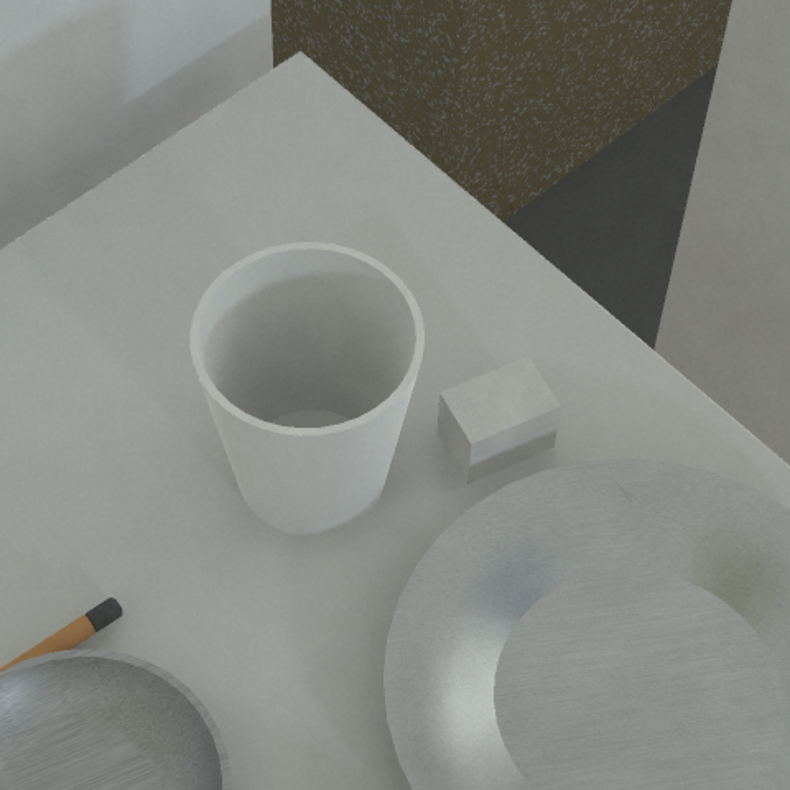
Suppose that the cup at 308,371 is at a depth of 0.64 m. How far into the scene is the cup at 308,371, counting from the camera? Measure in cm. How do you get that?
Depth ≈ 64.0 cm (your figure)
No estimate is needed, so the answer is 64.0 cm.
